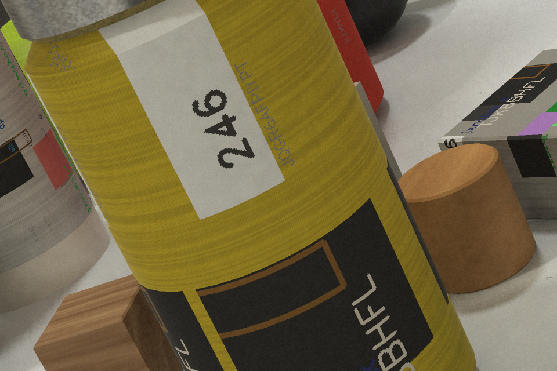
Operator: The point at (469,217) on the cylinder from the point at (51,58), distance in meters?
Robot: 0.129 m.
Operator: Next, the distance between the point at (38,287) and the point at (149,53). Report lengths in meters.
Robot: 0.252 m.
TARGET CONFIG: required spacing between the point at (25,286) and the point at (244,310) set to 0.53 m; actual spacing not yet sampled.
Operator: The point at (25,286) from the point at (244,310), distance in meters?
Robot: 0.23 m.
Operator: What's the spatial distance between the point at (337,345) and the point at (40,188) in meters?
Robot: 0.231 m.
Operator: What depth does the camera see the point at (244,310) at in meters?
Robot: 0.303 m.
